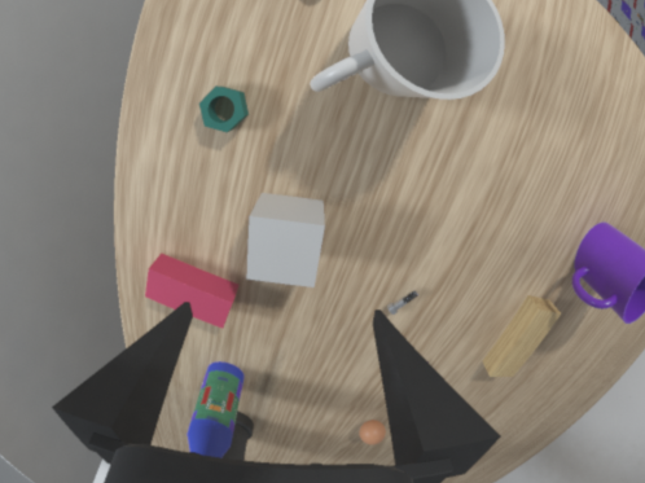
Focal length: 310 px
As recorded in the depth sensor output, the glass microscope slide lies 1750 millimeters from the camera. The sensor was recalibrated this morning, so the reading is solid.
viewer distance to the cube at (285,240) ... 213 millimeters
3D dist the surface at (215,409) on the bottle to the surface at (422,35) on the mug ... 399 millimeters
